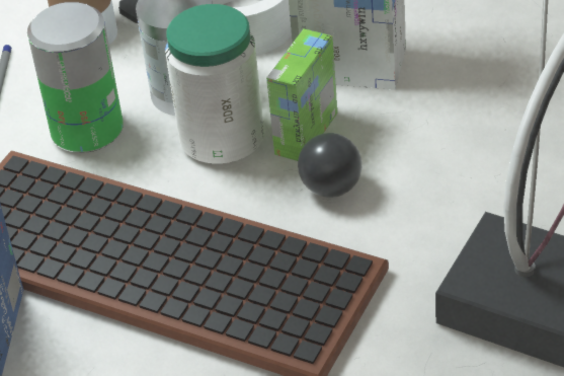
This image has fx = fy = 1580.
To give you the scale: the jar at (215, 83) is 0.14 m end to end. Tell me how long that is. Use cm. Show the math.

Actual size = 14.0 cm (from the question)
There's nothing to calculate: the length is 14.0 cm.
